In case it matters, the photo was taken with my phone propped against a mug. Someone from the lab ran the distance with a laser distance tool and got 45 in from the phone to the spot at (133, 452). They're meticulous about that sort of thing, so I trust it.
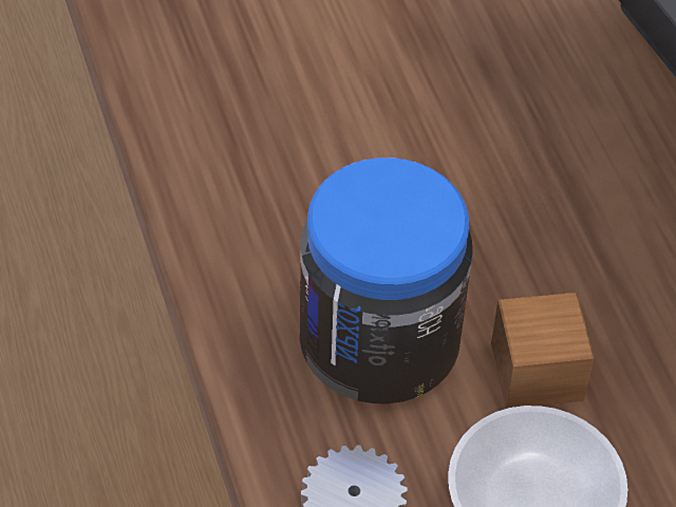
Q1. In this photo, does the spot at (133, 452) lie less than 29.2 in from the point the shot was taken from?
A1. nope

